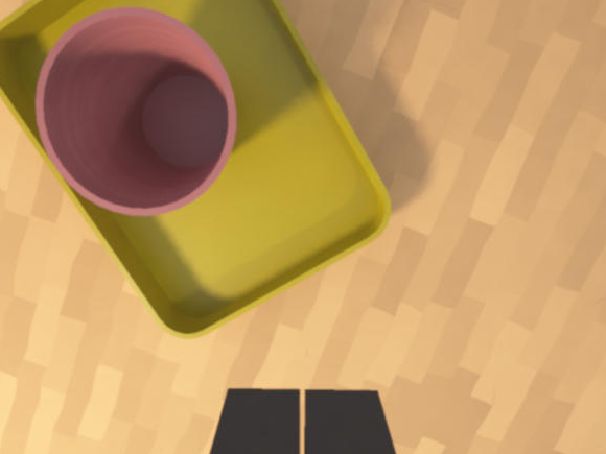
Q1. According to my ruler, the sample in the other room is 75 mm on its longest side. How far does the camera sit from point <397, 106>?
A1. It's roughly 247 mm from the lens.

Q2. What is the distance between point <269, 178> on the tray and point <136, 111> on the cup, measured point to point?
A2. 79 mm

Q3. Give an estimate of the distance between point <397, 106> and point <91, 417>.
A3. Close to 271 mm.

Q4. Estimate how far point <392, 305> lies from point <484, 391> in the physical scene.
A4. The distance is about 81 mm.

